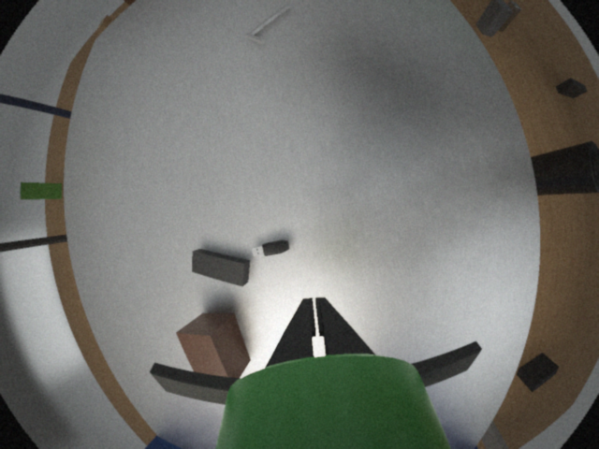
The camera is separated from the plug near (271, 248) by 18.8 centimeters.
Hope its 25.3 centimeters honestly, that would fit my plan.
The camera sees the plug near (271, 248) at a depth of 18.8 centimeters.
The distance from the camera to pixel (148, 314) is 24.6 centimeters.
